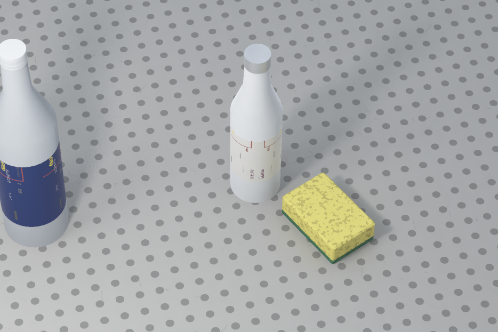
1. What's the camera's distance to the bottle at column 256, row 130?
2 m
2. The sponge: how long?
0.1 m
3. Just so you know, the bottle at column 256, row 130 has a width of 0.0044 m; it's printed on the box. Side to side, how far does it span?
Roughly 0.06 m. The 0.0044 m figure must have the wrong number or unit.
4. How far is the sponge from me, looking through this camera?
2.06 m
